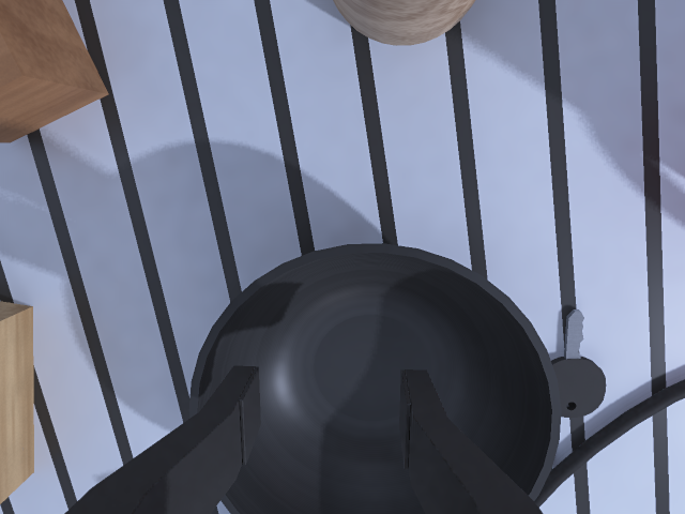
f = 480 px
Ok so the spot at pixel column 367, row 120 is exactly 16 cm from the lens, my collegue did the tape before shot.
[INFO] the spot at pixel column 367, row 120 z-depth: 16 cm
